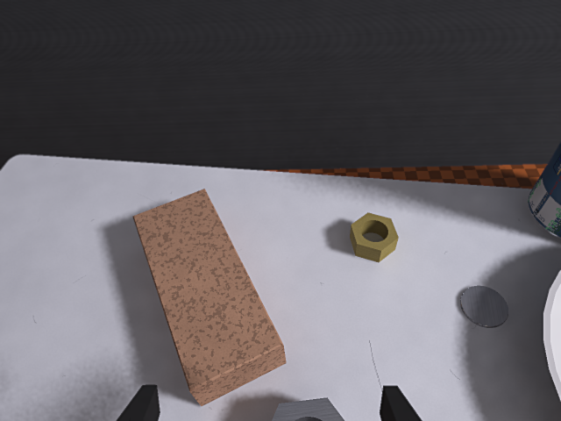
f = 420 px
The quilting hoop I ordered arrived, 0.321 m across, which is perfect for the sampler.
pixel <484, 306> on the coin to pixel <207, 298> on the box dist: 0.153 m
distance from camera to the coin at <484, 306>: 0.232 m
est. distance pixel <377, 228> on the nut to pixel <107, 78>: 0.531 m
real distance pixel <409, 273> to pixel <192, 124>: 0.53 m
